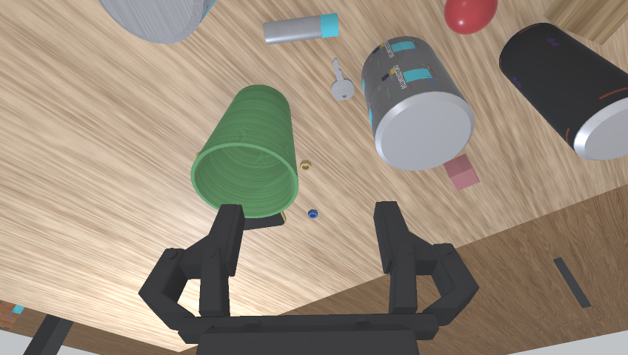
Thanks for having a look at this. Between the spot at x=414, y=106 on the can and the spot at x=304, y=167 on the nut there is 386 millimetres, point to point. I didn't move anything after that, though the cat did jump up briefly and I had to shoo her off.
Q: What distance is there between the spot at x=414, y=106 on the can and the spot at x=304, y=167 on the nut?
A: 386 millimetres
